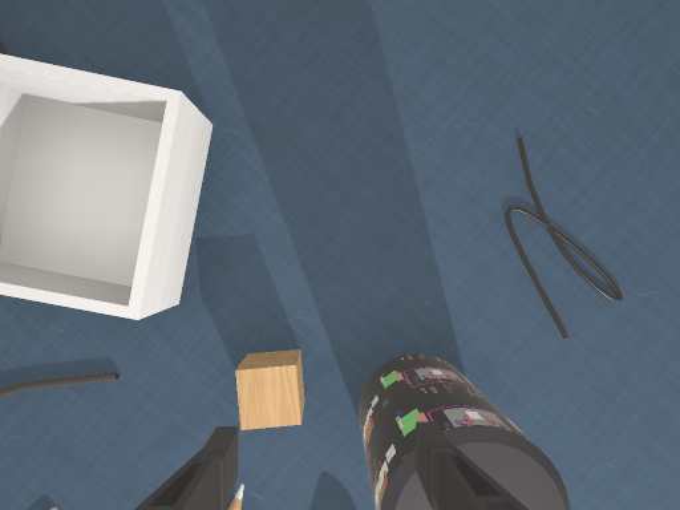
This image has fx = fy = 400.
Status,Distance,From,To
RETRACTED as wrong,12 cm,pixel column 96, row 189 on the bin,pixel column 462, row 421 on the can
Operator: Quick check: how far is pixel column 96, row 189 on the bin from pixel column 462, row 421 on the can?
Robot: Measured in 3D, the distance from pixel column 96, row 189 on the bin to pixel column 462, row 421 on the can is 24.2 cm.
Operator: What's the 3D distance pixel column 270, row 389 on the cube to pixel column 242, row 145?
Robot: Pixel column 270, row 389 on the cube and pixel column 242, row 145 are 14.9 cm apart.
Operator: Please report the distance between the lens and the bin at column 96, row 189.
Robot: The z-distance from the camera to the bin at column 96, row 189 is 24.5 cm.
